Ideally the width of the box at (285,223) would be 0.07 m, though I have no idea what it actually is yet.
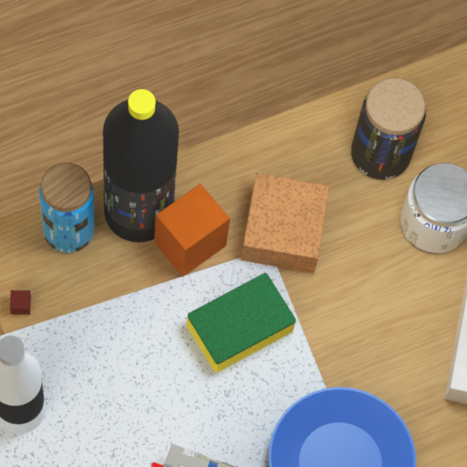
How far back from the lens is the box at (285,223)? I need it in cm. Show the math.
Actual span ≈ 9.3 cm
Endpoints: (248, 216), (322, 229)
Span in the image = √((322 − 248)² + (229 − 216)²) = 75 px
Focal length ≈ 1860 px
Distance from the camera = focal length × actual span ÷ span in the image = 1860 × 9.3 ÷ 75 = 230.6 cm
